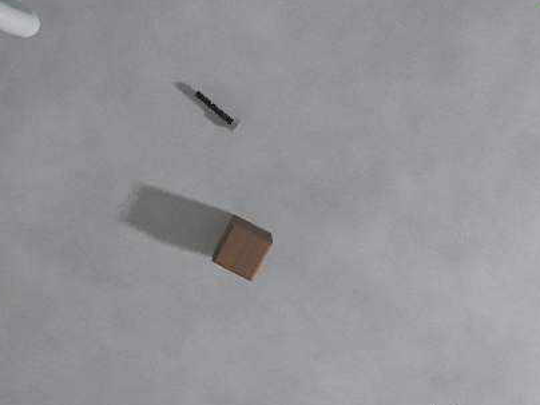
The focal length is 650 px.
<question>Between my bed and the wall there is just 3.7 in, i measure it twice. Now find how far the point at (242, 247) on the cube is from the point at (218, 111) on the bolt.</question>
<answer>2.7 in.</answer>
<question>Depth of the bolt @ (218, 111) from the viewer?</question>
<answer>12.7 in.</answer>
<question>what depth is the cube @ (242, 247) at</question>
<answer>12.5 in.</answer>
